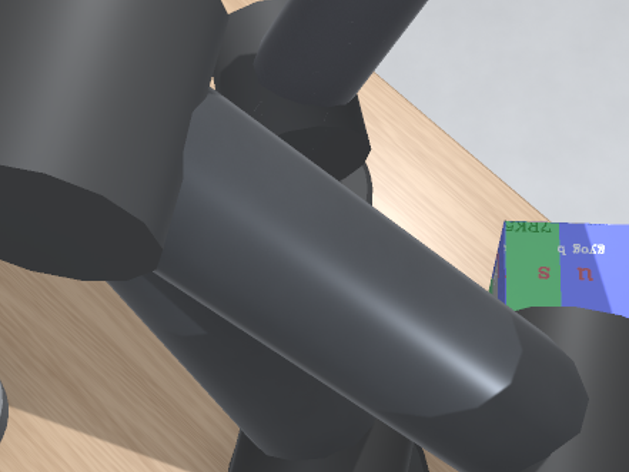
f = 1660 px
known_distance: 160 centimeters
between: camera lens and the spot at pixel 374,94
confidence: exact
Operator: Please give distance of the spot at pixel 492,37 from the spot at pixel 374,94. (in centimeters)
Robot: 103 centimeters.
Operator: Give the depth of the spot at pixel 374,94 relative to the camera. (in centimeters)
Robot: 160 centimeters.
